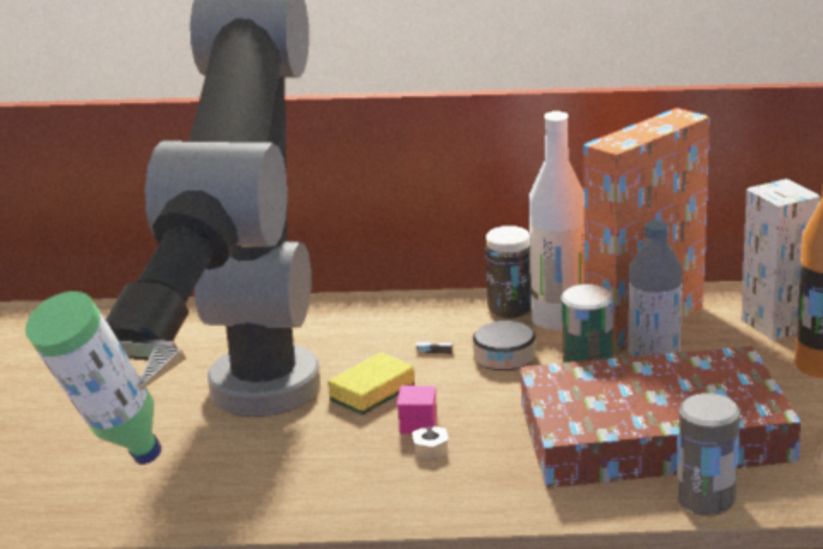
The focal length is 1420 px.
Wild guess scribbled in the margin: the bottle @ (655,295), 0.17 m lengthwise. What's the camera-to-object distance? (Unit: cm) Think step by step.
Physical size ≈ 17.7 cm
Edges: (655, 222), (655, 354)
Size in the image = 354 − 222 = 132 px
Depth = focal length × physical size ÷ size in the image = 1420 × 17.7 ÷ 132 = 190.4 cm
